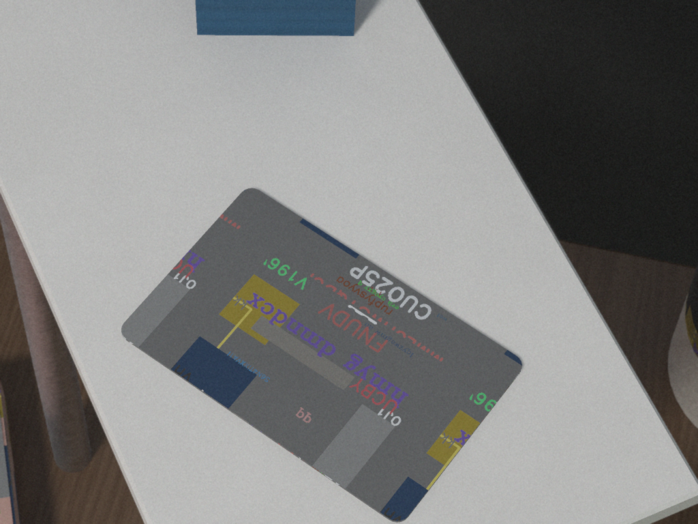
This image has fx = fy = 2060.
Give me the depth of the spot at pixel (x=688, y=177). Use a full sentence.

The camera depth at the spot at pixel (x=688, y=177) is 1.281 m.

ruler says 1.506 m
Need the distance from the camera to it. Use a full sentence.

The spot at pixel (x=688, y=177) is at a depth of 1.506 m.

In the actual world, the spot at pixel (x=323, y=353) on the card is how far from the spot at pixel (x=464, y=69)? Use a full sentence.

Measured in 3D, the distance from the spot at pixel (x=323, y=353) on the card to the spot at pixel (x=464, y=69) is 0.878 m.

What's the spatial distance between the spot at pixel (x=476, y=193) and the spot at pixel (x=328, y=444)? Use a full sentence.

The direct distance between the spot at pixel (x=476, y=193) and the spot at pixel (x=328, y=444) works out to 0.096 m.

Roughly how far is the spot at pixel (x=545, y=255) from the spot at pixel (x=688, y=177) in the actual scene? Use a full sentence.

The straight-line distance between the spot at pixel (x=545, y=255) and the spot at pixel (x=688, y=177) is 0.913 m.

